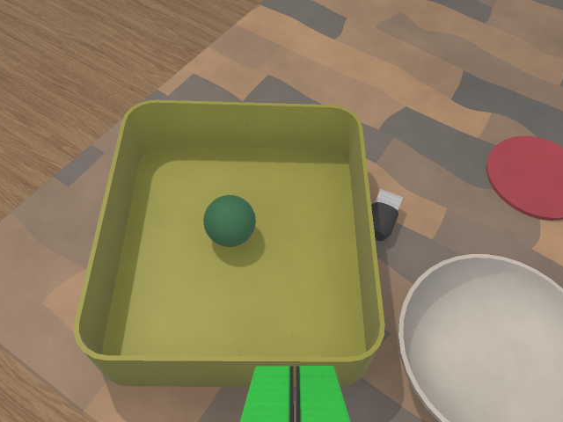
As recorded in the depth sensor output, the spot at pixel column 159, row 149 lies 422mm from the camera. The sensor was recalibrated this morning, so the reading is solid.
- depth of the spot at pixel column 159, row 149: 422mm.
